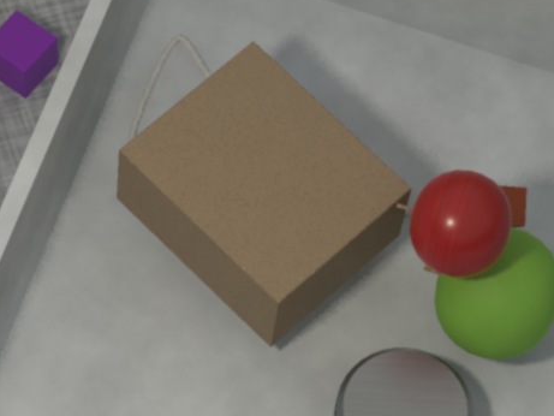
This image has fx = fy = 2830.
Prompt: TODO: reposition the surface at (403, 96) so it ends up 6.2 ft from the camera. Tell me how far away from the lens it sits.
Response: roughly 6.1 ft

